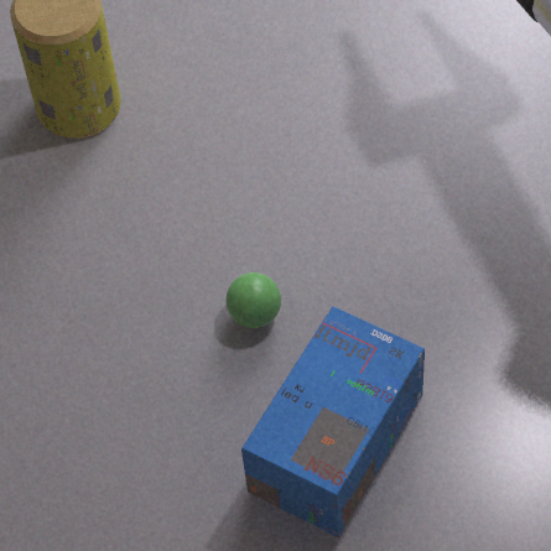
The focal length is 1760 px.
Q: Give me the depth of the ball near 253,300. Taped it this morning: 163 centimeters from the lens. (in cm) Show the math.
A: Distance from the camera = 163.0 cm (your figure)
There's nothing to calculate: the depth is 163.0 cm.
